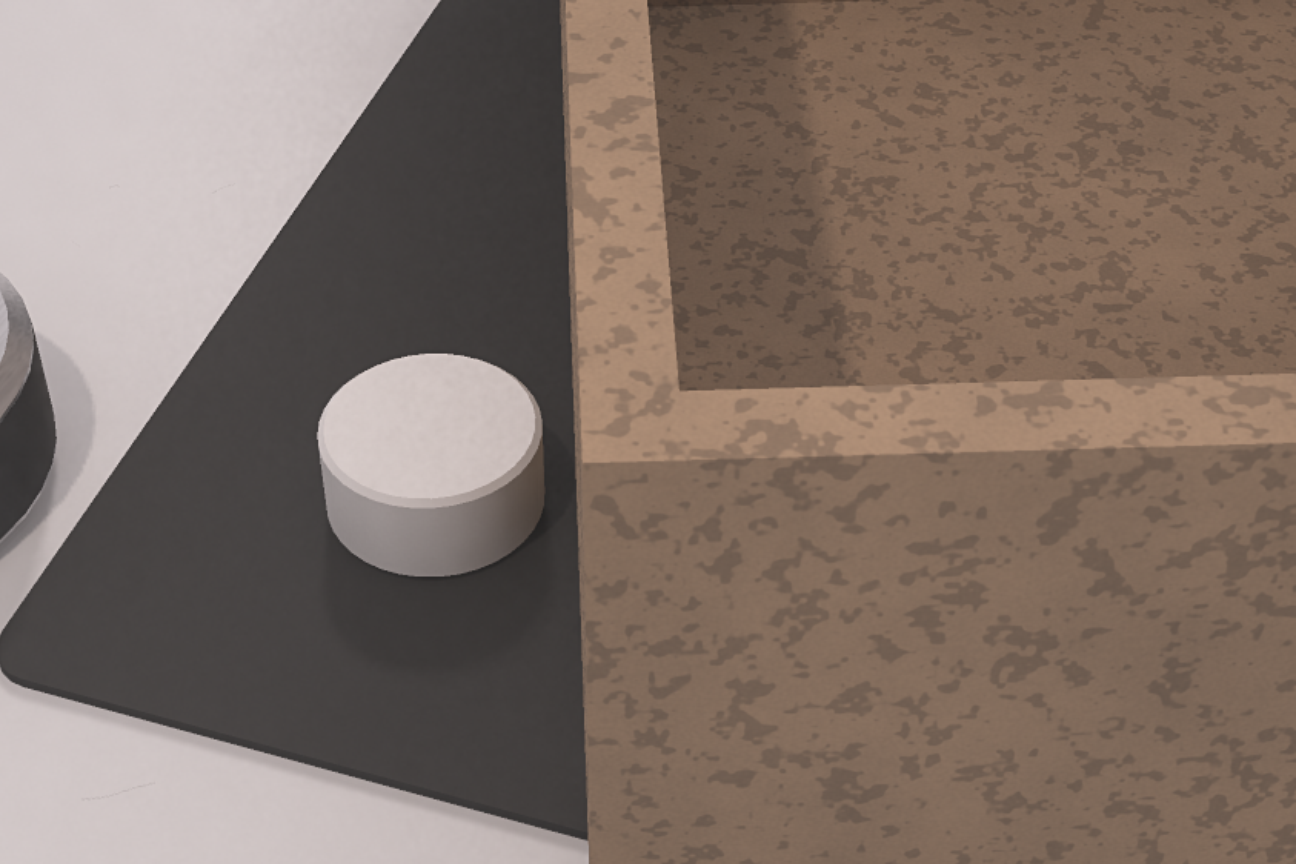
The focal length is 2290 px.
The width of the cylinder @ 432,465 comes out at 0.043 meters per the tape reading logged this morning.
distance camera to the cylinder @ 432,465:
0.443 meters
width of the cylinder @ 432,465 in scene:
0.043 meters
